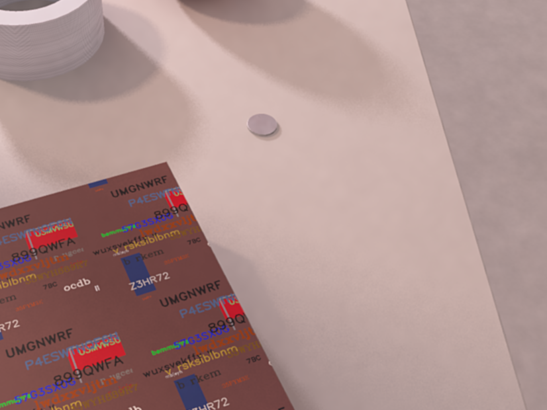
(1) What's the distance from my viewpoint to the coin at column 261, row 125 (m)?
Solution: 0.617 m.
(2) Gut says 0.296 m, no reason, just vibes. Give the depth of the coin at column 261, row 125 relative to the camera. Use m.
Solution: 0.617 m.
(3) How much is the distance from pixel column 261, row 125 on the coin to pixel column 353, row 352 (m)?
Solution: 0.177 m.
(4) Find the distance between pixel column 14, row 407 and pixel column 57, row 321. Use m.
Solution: 0.048 m.
